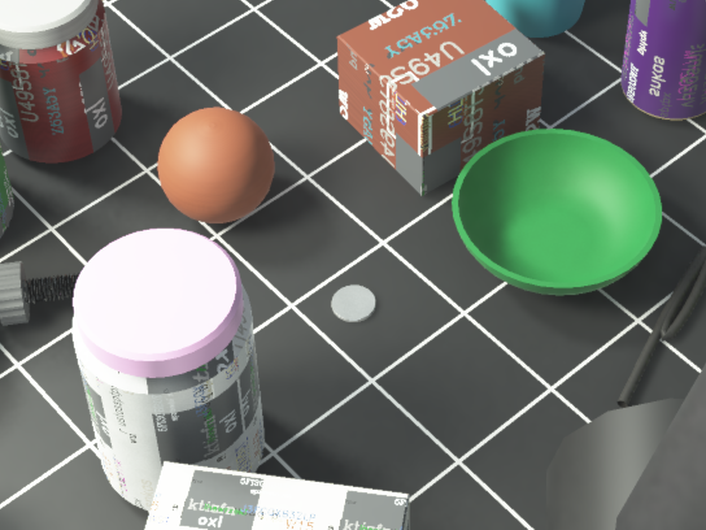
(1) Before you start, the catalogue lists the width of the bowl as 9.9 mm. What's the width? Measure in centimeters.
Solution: It looks closer to 9.9cm, so I'd double-check that 9.9 mm.
